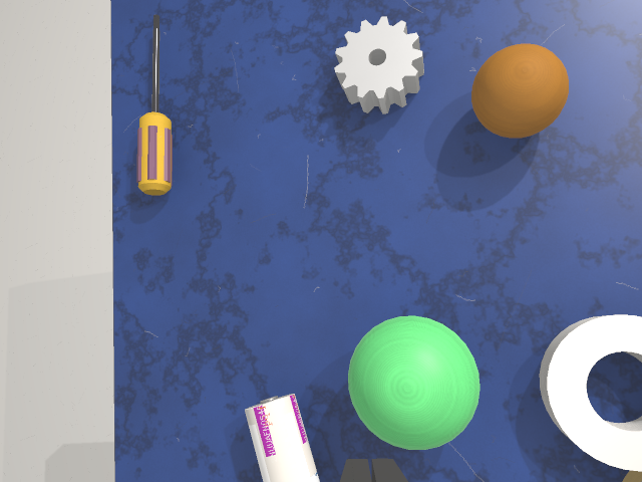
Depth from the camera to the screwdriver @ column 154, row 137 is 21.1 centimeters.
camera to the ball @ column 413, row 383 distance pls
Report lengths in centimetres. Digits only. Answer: 14.2
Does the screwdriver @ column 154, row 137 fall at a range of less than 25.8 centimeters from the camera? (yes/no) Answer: yes
